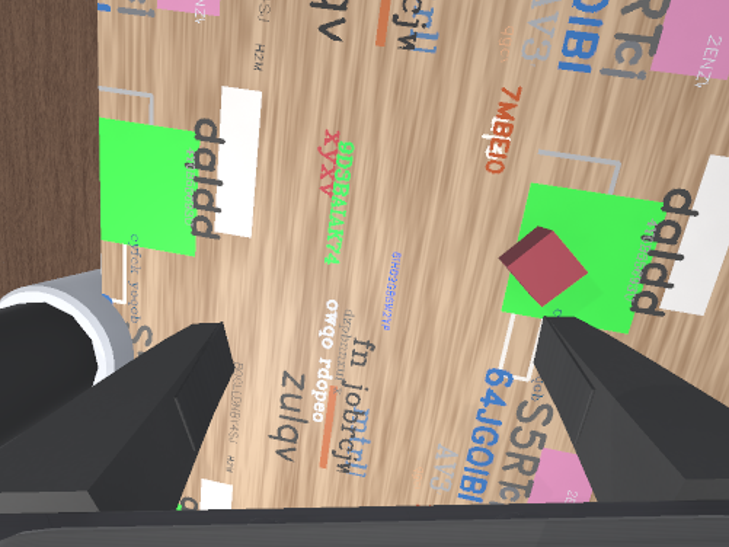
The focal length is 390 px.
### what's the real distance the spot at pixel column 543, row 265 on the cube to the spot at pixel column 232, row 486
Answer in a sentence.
It's about 0.259 m.

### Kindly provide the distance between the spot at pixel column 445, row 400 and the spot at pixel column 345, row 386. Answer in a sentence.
They're about 0.065 m apart.

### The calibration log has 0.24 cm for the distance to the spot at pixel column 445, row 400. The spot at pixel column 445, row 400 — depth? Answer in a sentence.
That 0.24 cm doesn't fit this picture. I'd estimate 0.244 m.

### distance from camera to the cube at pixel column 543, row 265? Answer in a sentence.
I'd estimate 0.192 m.

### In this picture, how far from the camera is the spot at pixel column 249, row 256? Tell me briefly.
0.246 m from the camera.

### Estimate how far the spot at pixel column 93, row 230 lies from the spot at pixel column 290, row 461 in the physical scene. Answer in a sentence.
That's roughly 1.374 m.

